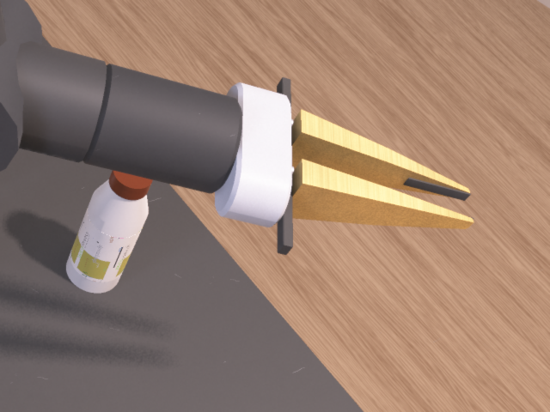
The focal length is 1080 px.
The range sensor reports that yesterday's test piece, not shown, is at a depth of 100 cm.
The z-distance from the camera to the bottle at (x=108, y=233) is 80.4 cm.
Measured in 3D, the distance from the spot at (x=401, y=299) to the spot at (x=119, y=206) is 123.2 cm.
